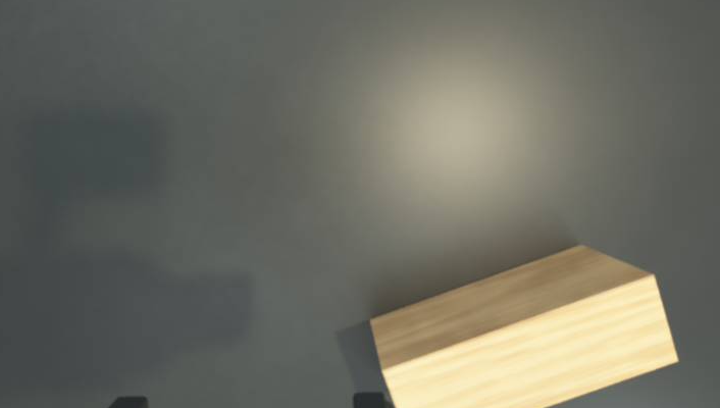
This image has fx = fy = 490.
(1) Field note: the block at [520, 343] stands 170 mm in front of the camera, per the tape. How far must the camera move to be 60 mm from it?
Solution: 110 mm
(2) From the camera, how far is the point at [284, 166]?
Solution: Around 206 mm
